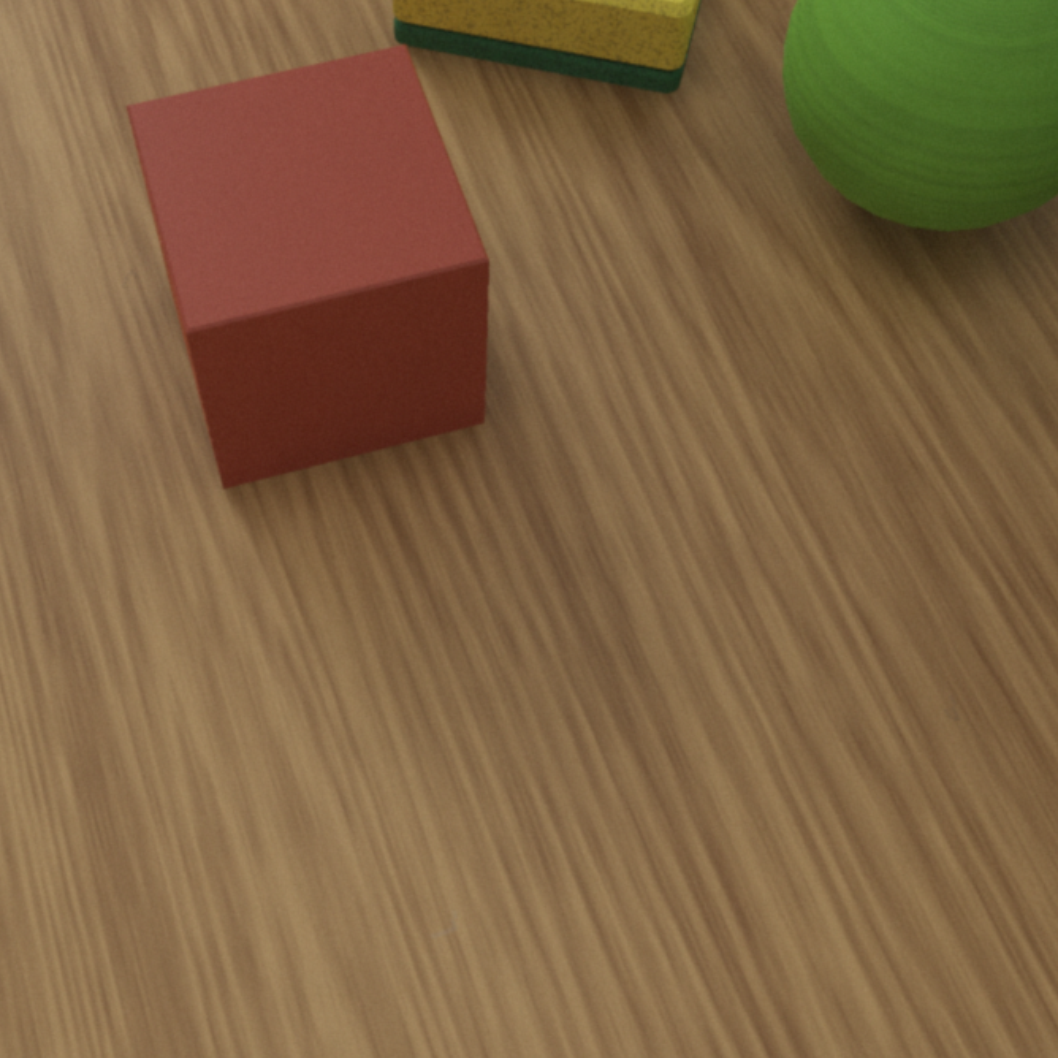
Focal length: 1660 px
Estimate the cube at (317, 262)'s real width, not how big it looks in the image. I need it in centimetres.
about 5 cm
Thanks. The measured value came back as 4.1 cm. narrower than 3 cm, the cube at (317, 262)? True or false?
false
